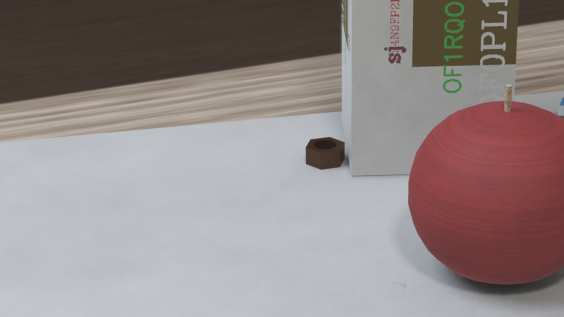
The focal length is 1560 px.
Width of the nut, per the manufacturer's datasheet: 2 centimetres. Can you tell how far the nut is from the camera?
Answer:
80.6 centimetres.
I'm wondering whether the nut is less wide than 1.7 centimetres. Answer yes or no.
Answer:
No.
